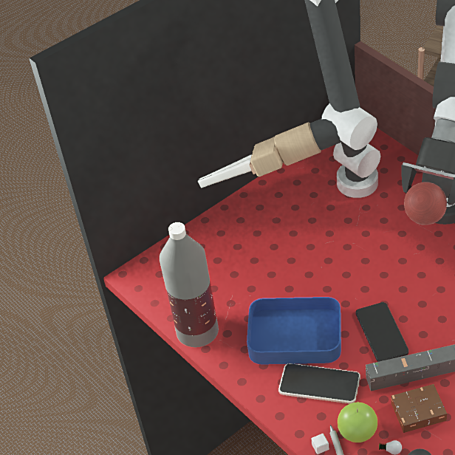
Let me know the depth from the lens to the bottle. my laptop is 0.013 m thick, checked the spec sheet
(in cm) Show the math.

Real size: about 8.5 cm
Edge pixels: (166, 288), (209, 280)
Apparent size = sqrt((209 - 166)^2 + (288 - 280)^2) = 44 px
Focal length: about 1100 px
Distance = focal length * real size / apparent size = 1100 * 8.5 / 44 = 212.5 cm
